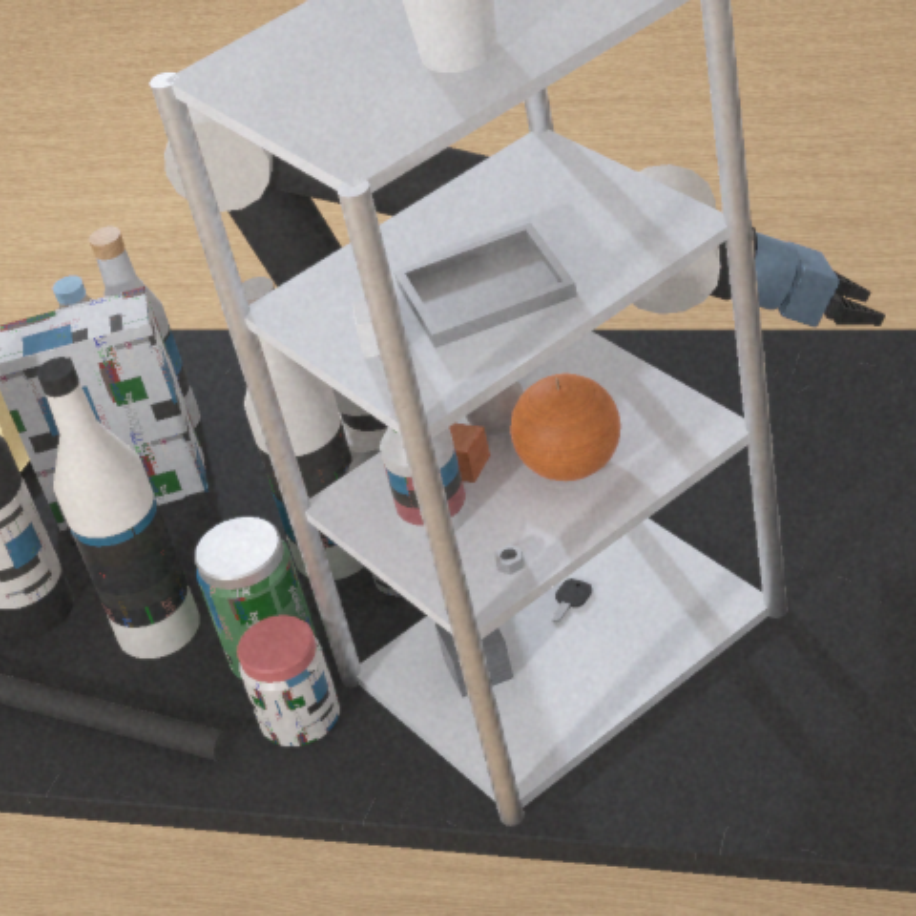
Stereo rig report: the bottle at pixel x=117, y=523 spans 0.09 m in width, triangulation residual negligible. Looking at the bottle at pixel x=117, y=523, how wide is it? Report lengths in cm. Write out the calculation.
Actual span ≈ 9.0 cm (given)
So the width is 9.0 cm.
